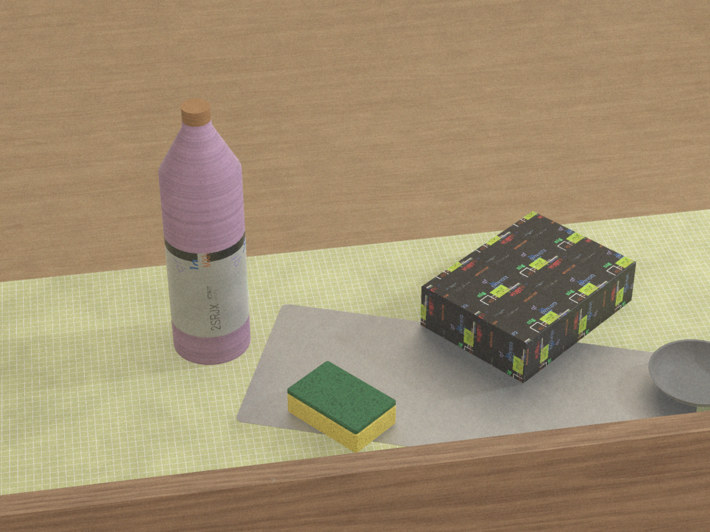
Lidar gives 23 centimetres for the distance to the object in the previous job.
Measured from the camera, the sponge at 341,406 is 173 centimetres away.
